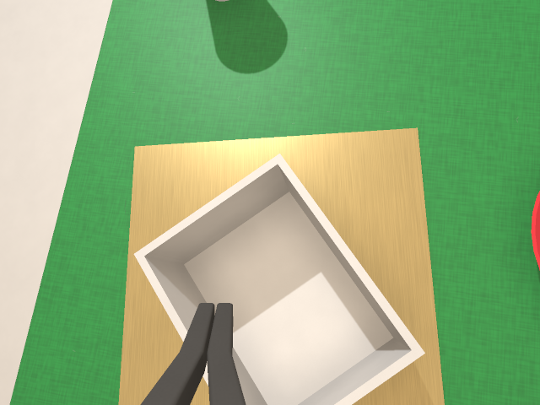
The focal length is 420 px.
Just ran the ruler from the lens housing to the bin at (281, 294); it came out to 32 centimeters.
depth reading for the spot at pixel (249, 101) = 36.4 centimeters
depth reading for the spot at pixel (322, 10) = 37.3 centimeters
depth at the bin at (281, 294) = 32 centimeters
